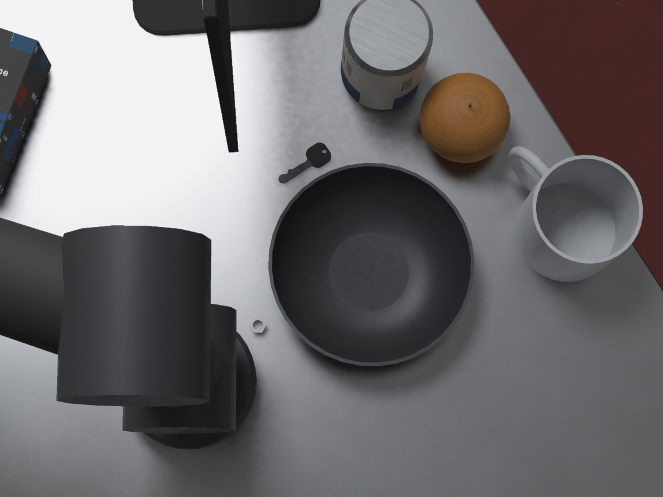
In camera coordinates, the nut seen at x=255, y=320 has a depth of 127.5 centimetres.
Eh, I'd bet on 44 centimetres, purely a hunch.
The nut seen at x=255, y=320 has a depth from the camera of 127.5 centimetres.
